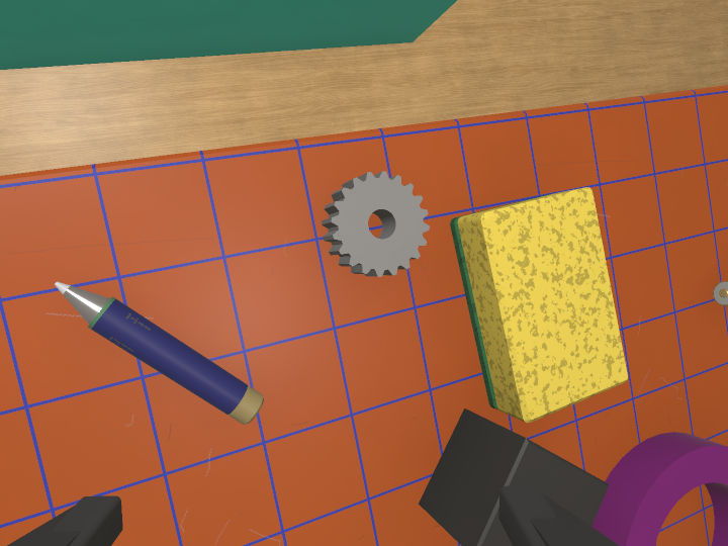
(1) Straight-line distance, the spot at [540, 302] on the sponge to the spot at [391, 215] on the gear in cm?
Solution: Looks like 7.5 cm.
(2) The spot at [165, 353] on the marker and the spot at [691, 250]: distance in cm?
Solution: Around 28.4 cm, point to point.
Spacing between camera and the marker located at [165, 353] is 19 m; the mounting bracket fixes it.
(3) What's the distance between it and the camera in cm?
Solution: Roughly 19.1 cm. The 19 m figure must have the wrong number or unit.
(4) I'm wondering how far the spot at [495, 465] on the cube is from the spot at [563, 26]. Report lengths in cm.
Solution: Straight line: 135.7 cm.
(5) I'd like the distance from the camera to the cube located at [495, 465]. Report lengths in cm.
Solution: I'd estimate 21.1 cm.
